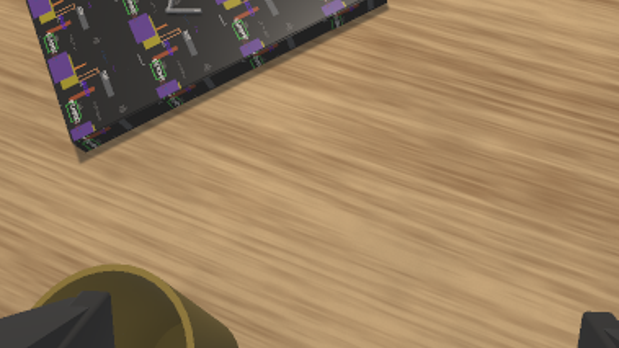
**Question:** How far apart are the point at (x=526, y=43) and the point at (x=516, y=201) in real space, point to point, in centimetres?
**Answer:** 11.4

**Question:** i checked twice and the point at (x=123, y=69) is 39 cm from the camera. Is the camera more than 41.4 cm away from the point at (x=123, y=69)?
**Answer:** No

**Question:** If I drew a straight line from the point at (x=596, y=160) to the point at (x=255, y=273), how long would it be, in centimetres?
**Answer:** 21.8

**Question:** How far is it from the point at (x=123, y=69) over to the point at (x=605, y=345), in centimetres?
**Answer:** 36

